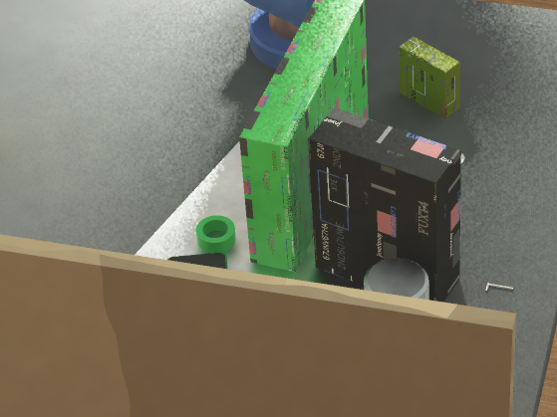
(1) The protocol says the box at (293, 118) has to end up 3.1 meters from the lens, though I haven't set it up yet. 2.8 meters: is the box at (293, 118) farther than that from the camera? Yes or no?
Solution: no
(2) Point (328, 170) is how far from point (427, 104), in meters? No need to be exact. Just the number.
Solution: 0.4
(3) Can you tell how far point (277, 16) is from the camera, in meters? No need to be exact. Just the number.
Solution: 2.7
